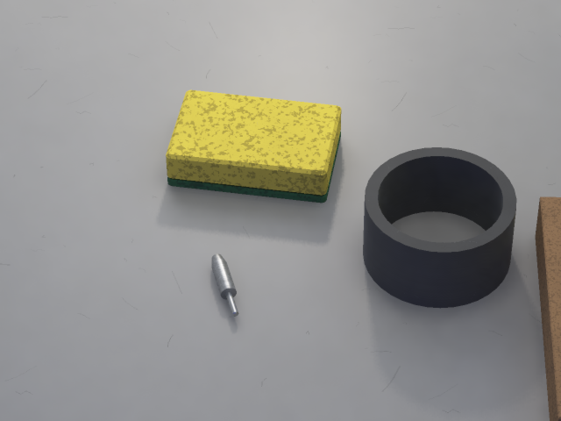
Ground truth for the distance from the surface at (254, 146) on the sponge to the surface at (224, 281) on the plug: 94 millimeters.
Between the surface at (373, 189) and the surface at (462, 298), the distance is 75 millimeters.
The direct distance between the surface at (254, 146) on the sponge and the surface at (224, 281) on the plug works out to 94 millimeters.
